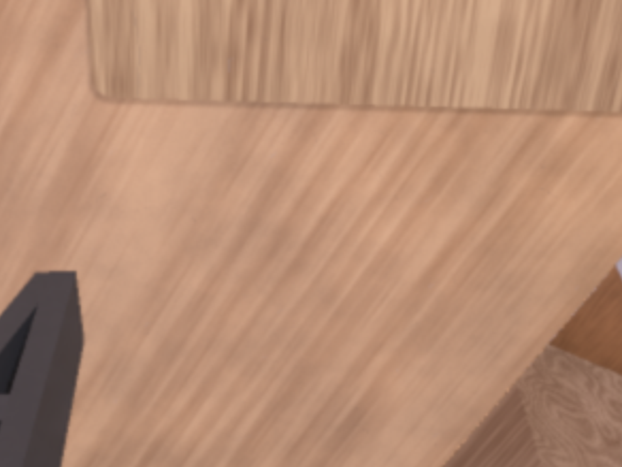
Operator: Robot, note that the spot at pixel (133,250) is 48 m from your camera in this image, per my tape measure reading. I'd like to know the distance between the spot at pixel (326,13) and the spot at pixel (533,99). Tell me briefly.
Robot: They're about 9.1cm apart.
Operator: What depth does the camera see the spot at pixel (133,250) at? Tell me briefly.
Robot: That 48 m doesn't fit this picture. I'd estimate 47.9cm.
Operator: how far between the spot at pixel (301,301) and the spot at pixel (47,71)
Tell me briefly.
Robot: I'd say 15.2cm.
